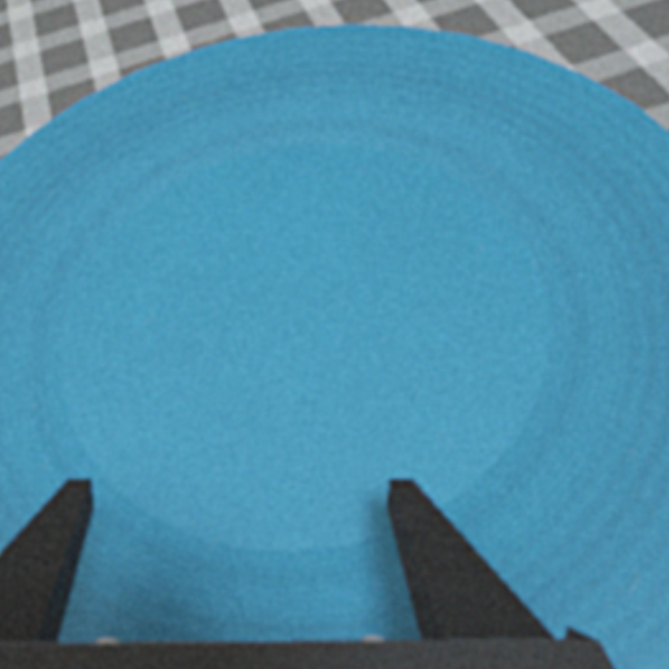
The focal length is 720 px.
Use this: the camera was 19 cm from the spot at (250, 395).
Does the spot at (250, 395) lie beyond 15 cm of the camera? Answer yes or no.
Yes.
